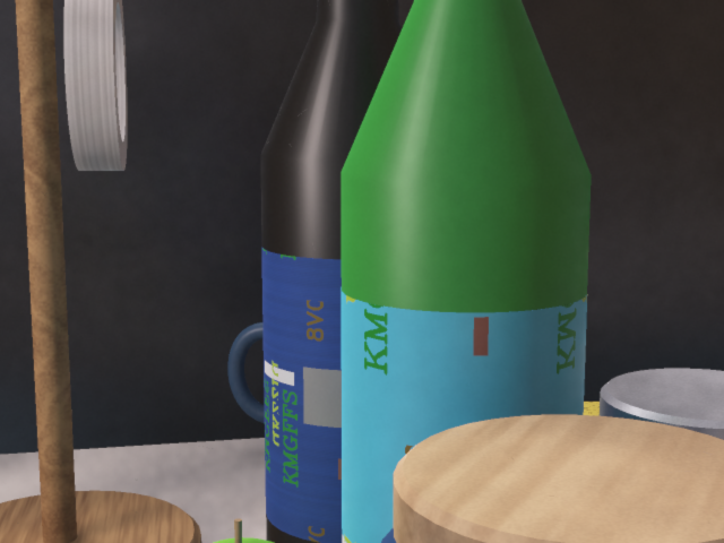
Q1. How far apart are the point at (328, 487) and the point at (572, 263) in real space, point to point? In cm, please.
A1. 15

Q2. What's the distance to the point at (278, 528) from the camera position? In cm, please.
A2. 42.9

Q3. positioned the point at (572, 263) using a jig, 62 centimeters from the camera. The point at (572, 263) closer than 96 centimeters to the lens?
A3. Yes.

